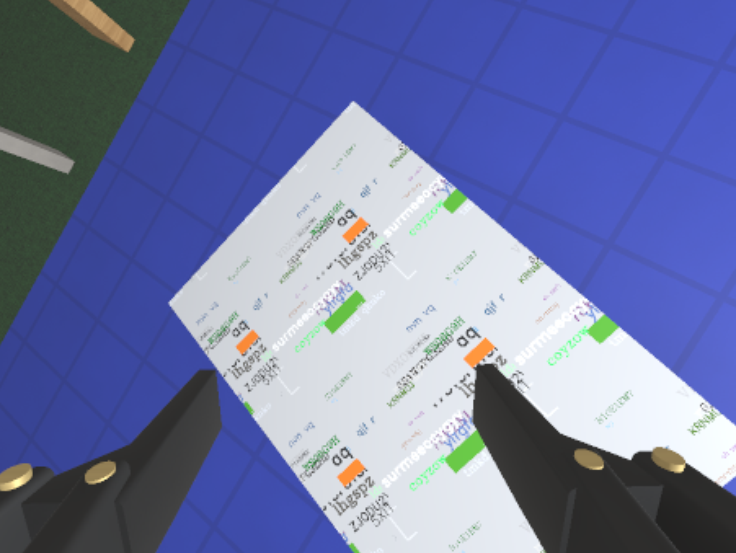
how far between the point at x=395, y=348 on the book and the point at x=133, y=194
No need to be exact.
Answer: 21 cm.
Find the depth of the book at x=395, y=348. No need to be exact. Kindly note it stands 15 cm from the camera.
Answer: 15 cm.
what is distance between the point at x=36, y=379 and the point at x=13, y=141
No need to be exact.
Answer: 142 cm.
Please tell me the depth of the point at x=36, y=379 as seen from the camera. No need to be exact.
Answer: 23 cm.
